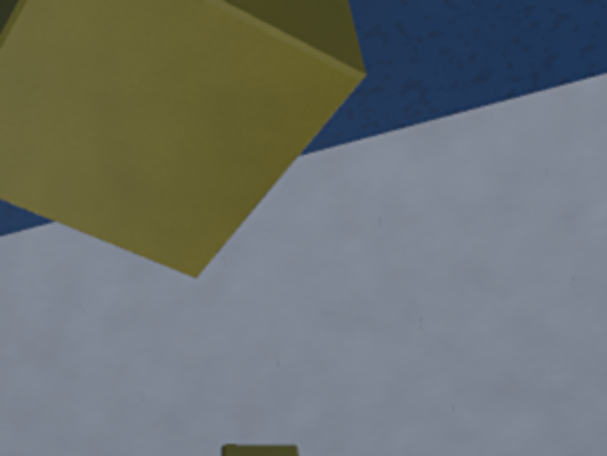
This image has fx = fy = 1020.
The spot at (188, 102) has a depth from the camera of 19 centimeters.
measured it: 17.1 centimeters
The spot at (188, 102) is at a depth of 17.1 centimeters.
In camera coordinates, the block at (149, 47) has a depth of 16.3 centimeters.
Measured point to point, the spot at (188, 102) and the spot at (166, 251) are 3.5 centimeters apart.
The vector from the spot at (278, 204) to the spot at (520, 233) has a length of 32 centimeters.
